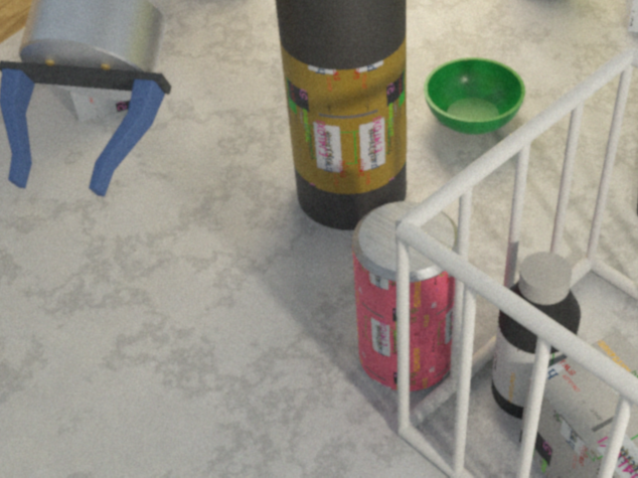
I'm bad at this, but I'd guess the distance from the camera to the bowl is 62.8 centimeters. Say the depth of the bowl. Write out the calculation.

True size ≈ 8.4 cm
Endpoints: (425, 96), (524, 96)
Size in pixels = 524 - 425 = 99 px
Focal length ≈ 1020 px
Distance = focal length * true size / size in pixels = 1020 * 8.4 / 99 = 86.5 cm
